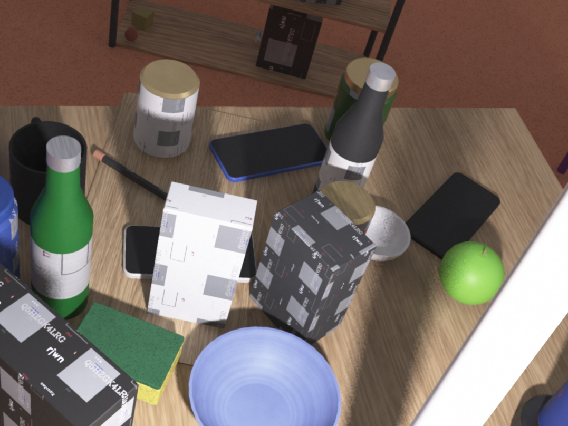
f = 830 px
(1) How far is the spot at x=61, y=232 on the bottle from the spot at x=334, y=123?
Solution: The 3D distance between the spot at x=61, y=232 on the bottle and the spot at x=334, y=123 comes to 478mm.
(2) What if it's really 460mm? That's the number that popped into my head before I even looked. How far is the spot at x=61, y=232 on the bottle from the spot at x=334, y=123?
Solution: From the spot at x=61, y=232 on the bottle to the spot at x=334, y=123 it is 478mm.
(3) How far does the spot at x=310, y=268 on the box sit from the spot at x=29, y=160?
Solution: The spot at x=310, y=268 on the box and the spot at x=29, y=160 are 378mm apart.
